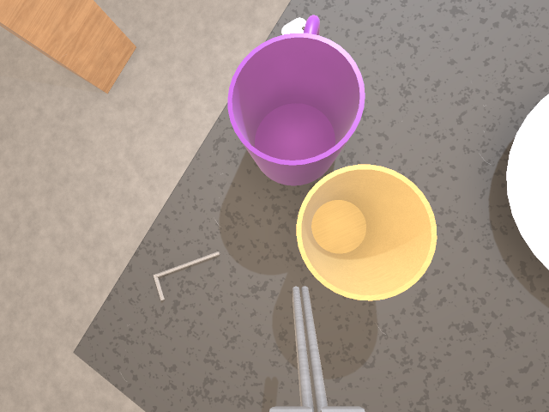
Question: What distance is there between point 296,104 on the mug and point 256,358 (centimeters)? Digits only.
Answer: 25.2

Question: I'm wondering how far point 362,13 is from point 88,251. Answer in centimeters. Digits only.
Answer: 143.4

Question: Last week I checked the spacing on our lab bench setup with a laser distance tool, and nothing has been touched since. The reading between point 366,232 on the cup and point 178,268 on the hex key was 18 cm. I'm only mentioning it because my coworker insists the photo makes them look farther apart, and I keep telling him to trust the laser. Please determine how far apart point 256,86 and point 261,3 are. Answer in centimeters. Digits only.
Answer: 126.7

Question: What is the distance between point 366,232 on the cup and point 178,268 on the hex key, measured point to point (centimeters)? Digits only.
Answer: 18

